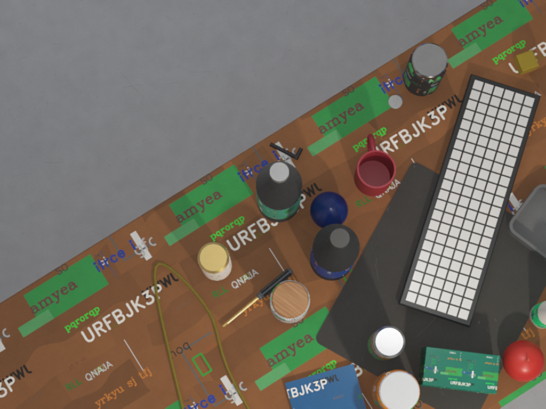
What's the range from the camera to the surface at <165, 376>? 2.27 metres.
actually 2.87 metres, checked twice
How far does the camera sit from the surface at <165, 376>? 2.87 metres.
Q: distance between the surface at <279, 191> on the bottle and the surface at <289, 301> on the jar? 0.26 metres.
